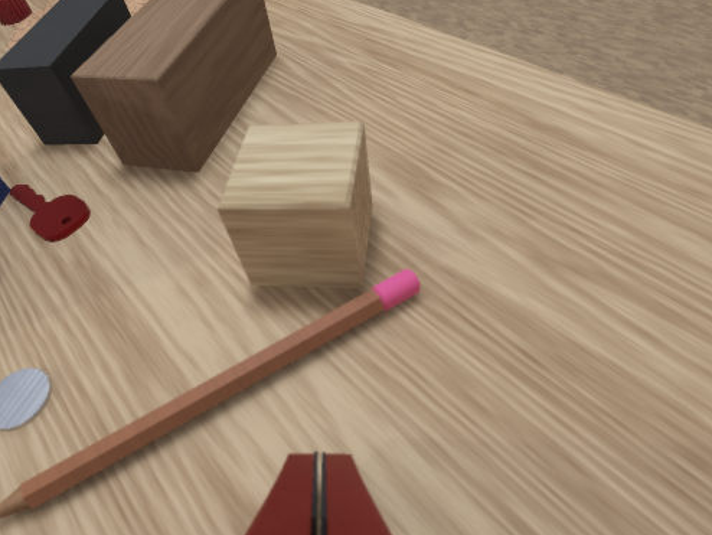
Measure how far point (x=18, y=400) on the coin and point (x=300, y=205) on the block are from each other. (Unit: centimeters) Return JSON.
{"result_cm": 11.2}
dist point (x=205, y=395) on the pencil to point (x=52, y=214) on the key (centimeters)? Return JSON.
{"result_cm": 12.6}
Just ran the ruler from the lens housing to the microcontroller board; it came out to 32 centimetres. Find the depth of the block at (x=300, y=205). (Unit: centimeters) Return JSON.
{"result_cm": 14.1}
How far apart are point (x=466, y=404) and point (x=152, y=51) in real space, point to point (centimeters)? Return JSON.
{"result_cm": 17.8}
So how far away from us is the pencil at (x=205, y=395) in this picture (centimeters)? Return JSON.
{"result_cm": 13.9}
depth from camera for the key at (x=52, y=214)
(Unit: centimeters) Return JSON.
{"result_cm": 20.6}
